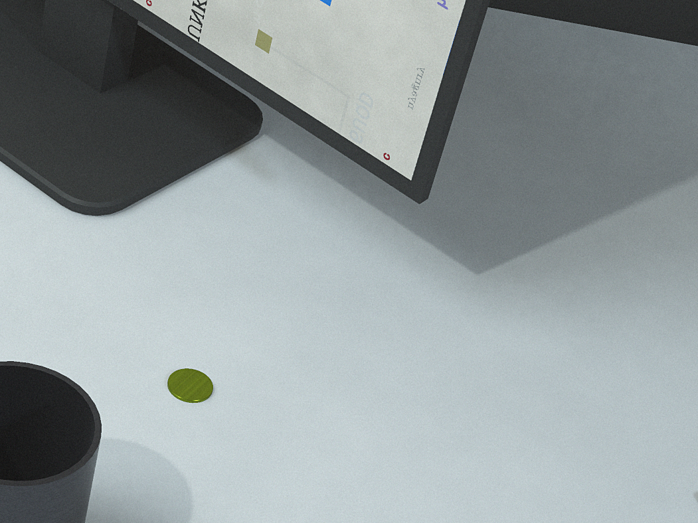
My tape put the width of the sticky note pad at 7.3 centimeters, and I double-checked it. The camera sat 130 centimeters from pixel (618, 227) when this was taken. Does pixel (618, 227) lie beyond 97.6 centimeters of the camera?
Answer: yes
